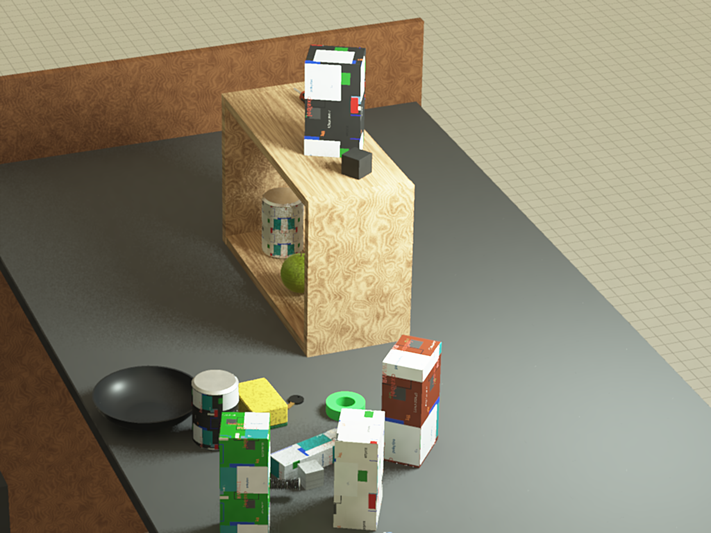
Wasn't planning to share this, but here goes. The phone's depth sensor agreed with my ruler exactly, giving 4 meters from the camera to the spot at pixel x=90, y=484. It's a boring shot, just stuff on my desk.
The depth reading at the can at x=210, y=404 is 3 meters.
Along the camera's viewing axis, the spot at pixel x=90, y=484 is 4 meters out.
